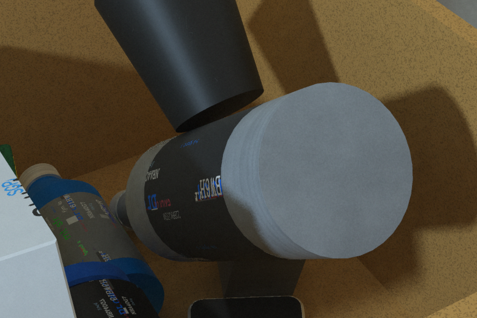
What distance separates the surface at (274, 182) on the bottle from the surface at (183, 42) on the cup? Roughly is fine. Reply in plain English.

About 13 centimetres.

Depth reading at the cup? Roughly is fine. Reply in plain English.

Its depth is about 48 centimetres.

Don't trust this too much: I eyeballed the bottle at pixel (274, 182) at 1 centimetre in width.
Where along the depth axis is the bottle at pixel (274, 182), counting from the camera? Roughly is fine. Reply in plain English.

39 centimetres or so.

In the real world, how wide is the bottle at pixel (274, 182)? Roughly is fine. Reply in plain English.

I'd say 7 centimetres.

